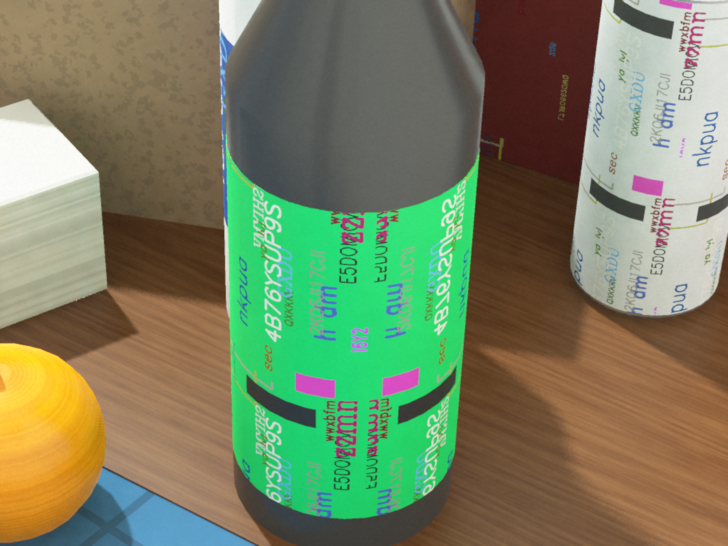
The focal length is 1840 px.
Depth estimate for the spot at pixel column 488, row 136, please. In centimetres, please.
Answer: Roughly 71.3 cm from the viewpoint.
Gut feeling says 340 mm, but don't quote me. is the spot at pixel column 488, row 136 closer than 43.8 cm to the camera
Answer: No.
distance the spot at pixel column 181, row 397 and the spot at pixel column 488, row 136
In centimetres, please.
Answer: Roughly 17.8 cm in a straight line.
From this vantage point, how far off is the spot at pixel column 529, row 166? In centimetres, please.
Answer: 71.2 cm, roughly.
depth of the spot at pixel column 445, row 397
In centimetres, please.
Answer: 53.6 cm or so.
